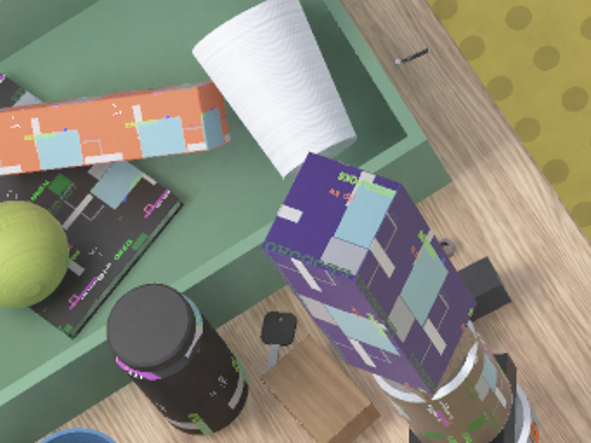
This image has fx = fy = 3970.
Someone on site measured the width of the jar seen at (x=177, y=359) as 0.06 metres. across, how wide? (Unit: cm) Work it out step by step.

True span = 6.0 cm (from the question)
There's nothing to calculate: the width is 6.0 cm.
